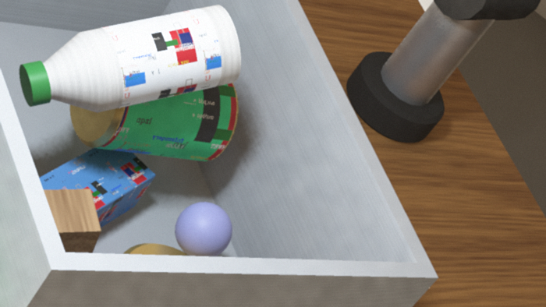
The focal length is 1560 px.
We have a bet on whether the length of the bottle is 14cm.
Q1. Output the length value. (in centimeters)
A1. 15.5

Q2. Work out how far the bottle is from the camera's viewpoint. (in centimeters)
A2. 107.9

